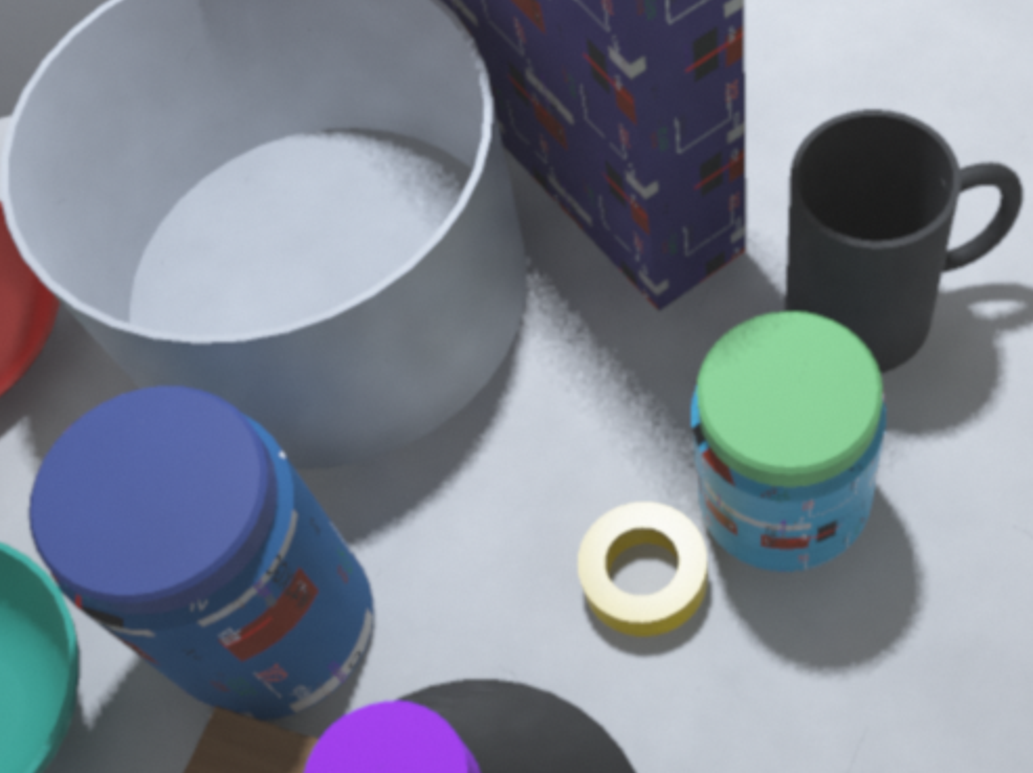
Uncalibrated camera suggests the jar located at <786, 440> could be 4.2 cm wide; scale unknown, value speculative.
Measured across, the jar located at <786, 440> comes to 7.2 cm.
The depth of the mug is 61.8 cm.
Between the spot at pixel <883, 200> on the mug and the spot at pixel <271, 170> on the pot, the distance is 30.7 cm.
